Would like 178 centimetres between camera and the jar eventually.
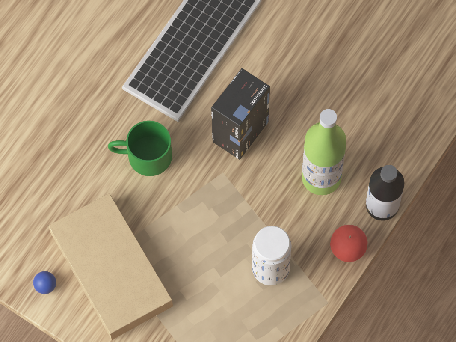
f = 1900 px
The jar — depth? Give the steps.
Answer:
Actual size ≈ 6.9 cm
Edges: (252, 255), (290, 256)
Size in the image = √((290 − 252)² + (256 − 255)²) = 38 px
Depth = focal length × actual size ÷ size in the image = 1900 × 6.9 ÷ 38 = 345.0 cm
